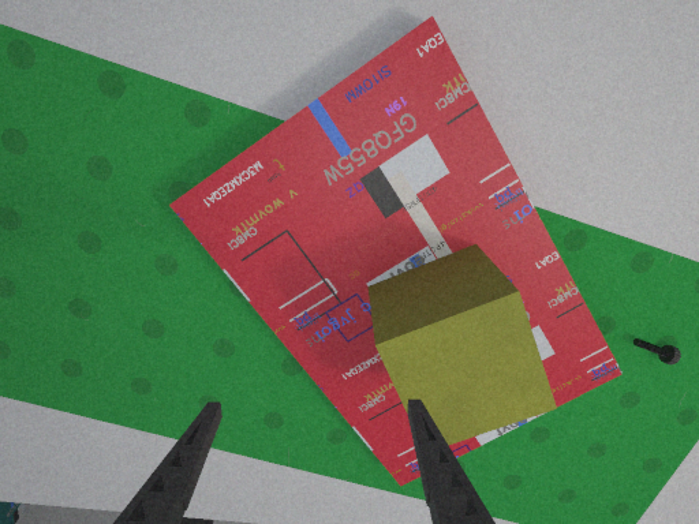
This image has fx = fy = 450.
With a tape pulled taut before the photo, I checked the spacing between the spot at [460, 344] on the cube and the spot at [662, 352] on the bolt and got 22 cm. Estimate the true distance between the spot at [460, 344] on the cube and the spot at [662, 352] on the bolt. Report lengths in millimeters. 220
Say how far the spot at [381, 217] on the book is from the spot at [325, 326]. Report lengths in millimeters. 90
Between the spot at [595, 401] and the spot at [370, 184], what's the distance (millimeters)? 273
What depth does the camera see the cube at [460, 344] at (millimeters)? 239
